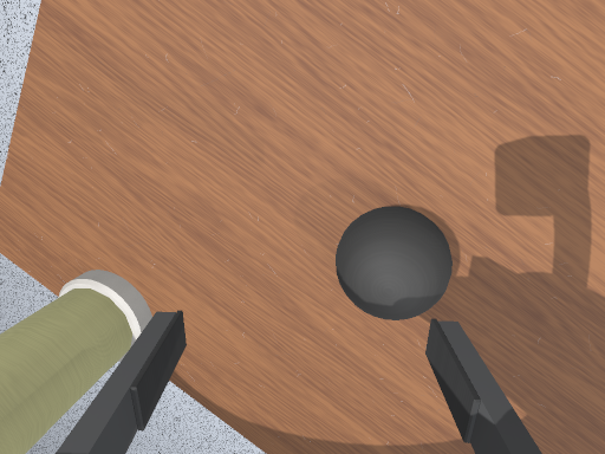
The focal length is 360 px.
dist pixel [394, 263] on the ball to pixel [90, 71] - 25 centimetres
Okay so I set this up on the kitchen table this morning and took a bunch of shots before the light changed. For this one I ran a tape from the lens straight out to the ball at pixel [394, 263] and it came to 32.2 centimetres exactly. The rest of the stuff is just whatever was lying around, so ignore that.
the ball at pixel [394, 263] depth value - 32.2 centimetres
